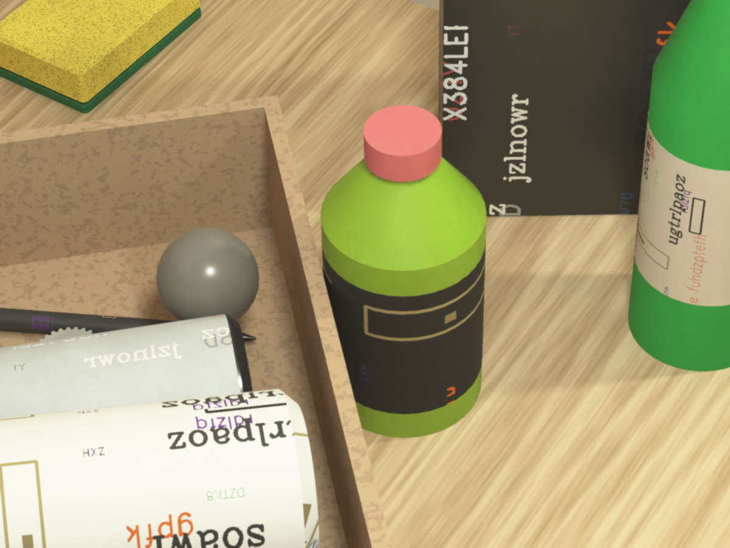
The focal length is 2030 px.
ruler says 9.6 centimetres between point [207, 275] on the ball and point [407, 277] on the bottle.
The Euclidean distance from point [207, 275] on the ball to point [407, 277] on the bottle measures 9.6 centimetres.
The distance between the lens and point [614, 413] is 92.1 centimetres.
